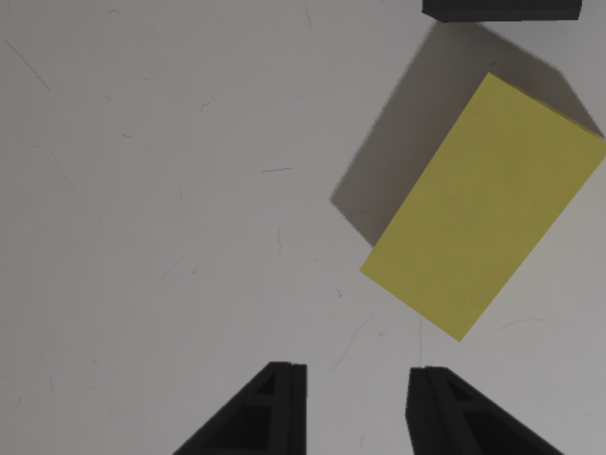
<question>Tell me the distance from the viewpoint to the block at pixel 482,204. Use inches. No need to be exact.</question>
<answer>9in</answer>
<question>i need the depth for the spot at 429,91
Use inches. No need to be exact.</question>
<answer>10in</answer>
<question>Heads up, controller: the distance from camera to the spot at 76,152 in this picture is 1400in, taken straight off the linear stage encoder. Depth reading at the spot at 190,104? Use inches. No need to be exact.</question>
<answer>12in</answer>
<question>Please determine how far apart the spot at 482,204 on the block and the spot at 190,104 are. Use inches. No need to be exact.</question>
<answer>6in</answer>
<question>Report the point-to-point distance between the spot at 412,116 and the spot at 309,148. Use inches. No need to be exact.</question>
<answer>2in</answer>
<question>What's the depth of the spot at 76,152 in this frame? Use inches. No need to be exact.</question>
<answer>Roughly 13in. The 1400in figure must have the wrong number or unit.</answer>
